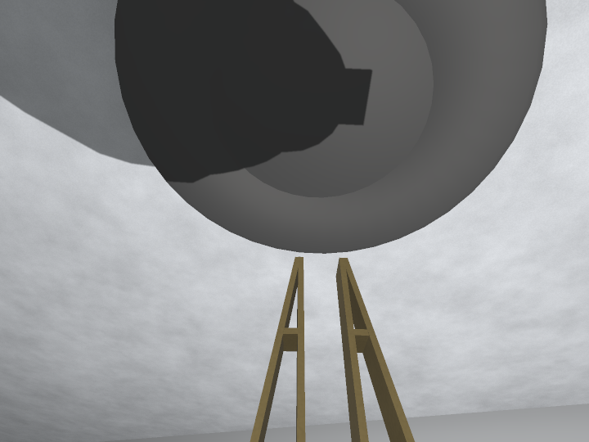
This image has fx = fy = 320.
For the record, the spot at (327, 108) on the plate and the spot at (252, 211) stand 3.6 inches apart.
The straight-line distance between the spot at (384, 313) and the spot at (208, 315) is 7.5 inches.
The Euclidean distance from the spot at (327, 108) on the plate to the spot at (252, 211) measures 3.6 inches.
